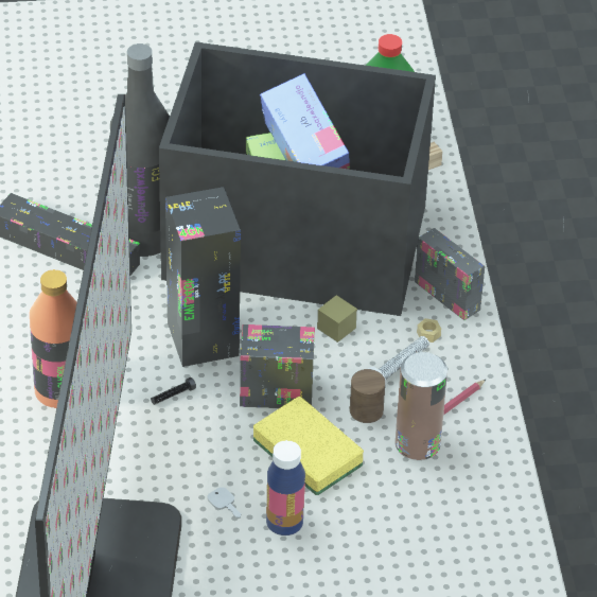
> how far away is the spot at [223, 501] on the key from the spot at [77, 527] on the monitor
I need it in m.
0.37
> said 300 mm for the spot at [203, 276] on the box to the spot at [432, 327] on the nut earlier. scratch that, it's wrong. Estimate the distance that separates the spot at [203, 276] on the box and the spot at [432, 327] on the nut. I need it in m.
0.32
